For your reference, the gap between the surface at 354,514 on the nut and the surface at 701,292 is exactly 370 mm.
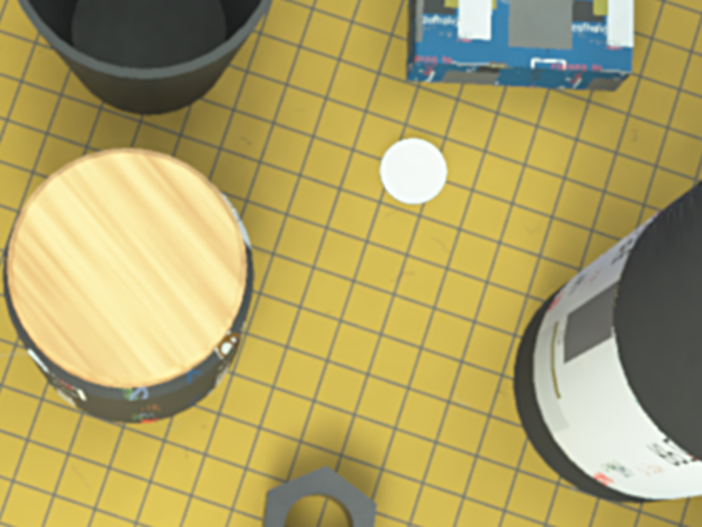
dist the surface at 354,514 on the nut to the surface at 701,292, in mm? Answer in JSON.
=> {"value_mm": 370}
